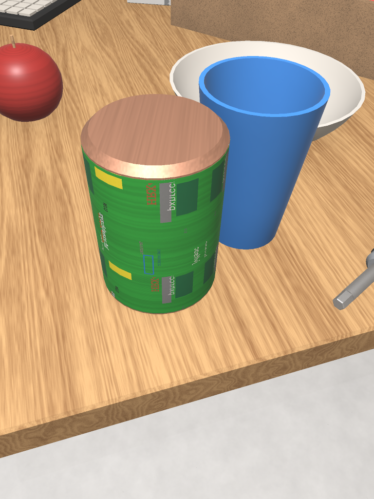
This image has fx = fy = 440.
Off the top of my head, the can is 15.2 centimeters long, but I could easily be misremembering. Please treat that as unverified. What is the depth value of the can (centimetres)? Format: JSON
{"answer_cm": 20.3}

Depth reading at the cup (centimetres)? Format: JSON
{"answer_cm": 23.8}

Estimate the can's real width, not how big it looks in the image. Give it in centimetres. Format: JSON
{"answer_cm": 7}

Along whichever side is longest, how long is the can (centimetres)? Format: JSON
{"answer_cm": 12.5}

